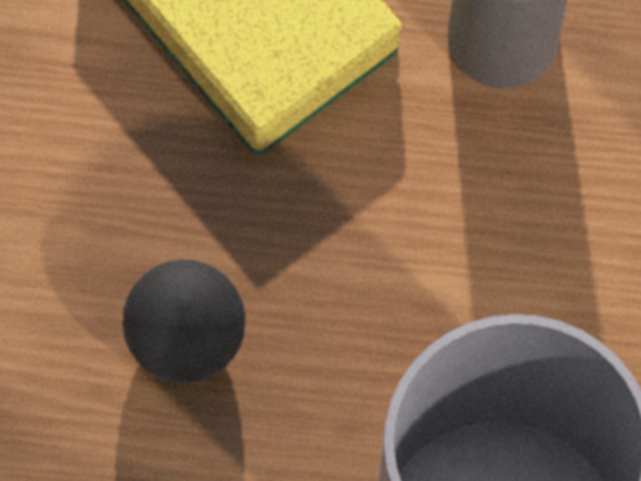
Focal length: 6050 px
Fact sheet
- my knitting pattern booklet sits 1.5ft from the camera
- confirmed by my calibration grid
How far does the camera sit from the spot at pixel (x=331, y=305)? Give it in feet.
6.9ft
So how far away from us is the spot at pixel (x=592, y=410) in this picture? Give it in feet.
6.7ft
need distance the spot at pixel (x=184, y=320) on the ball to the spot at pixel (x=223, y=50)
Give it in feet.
0.4ft
